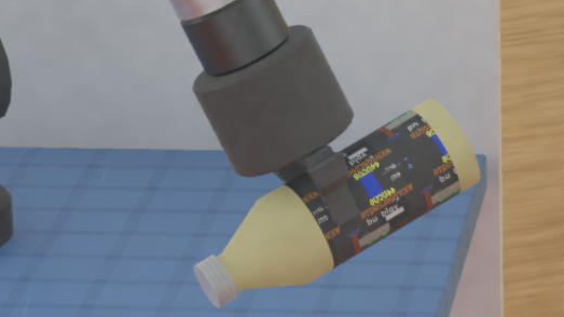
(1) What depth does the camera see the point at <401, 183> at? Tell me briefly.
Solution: Roughly 251 cm.
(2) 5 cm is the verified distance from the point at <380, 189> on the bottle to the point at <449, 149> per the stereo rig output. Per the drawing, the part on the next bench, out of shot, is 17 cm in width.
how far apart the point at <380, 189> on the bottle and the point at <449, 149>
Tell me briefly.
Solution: 5 cm
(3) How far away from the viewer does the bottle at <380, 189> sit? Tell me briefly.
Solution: 249 cm.
